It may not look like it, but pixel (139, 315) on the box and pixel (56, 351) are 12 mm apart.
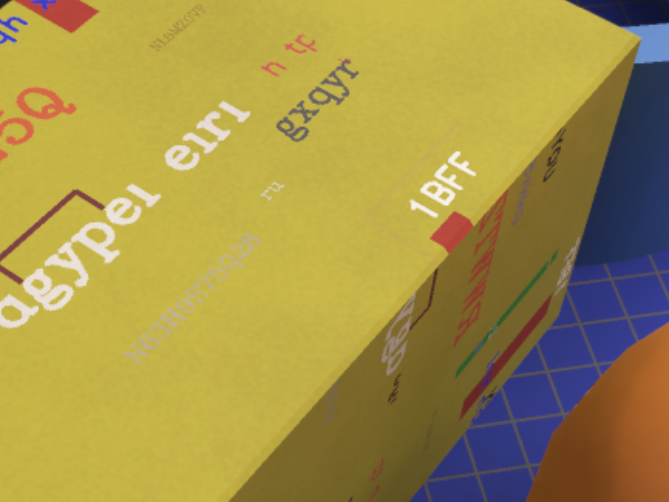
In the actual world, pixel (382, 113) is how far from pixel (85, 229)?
Straight line: 48 mm.
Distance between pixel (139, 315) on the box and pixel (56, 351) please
I get 12 mm.
